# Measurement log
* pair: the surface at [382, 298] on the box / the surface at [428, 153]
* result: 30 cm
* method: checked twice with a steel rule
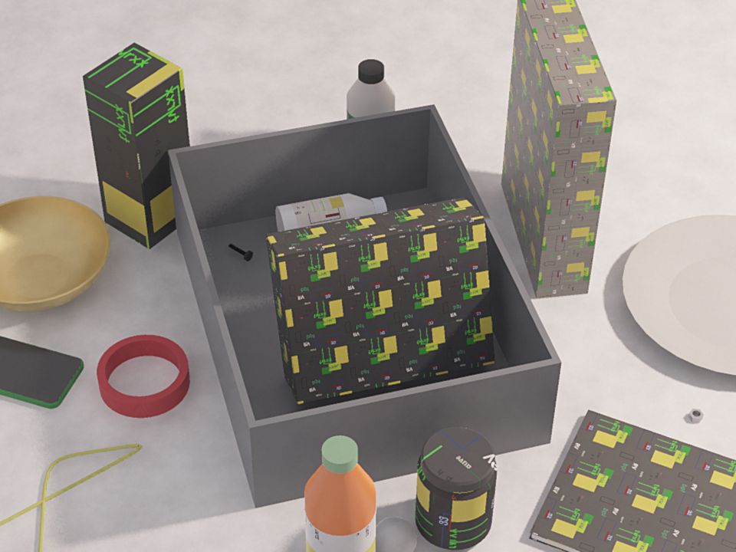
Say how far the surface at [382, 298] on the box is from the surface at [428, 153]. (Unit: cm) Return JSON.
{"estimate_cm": 30}
